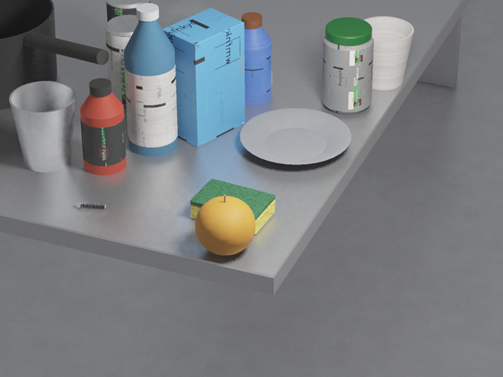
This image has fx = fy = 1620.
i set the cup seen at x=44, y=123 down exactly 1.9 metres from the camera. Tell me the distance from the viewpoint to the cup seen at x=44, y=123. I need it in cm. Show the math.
Distance: about 190.0 cm (given)
So the depth is 190.0 cm.
